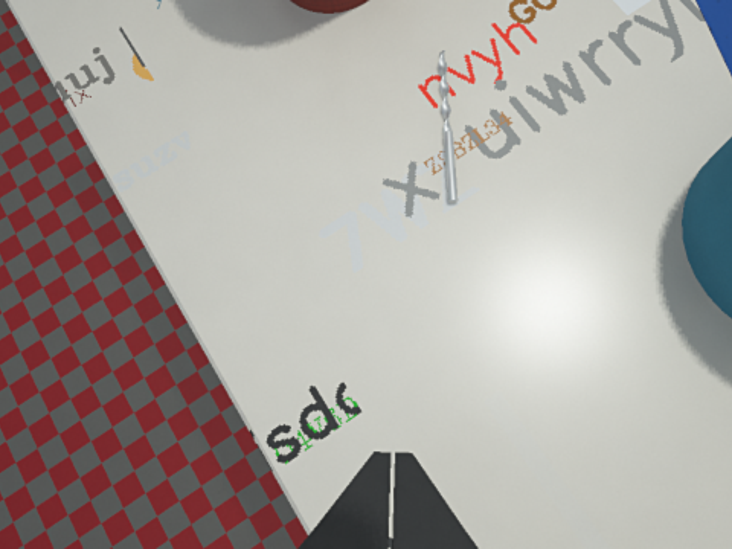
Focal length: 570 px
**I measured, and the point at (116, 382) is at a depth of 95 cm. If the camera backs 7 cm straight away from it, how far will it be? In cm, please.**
102 cm

